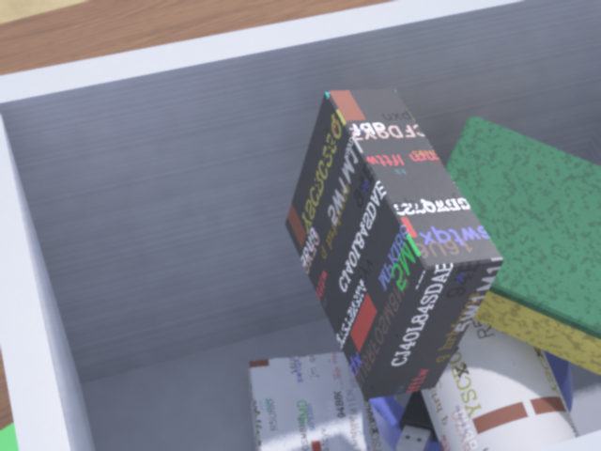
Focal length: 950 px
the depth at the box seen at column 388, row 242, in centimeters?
31.1

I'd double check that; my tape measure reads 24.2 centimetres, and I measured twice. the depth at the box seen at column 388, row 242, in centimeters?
24.2

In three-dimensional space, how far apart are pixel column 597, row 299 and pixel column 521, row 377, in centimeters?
3.4

